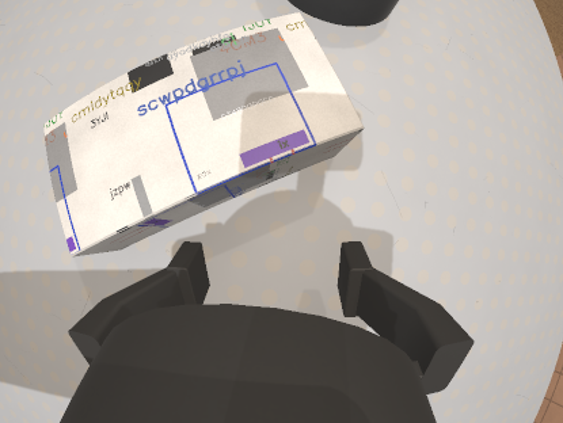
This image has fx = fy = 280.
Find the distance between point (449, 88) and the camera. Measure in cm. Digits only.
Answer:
17
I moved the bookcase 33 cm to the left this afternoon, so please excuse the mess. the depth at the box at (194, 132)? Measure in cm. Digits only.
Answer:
10.3
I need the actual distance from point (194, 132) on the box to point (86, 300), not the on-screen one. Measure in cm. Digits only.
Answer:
13.1
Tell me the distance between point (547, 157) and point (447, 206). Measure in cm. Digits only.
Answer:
15.4
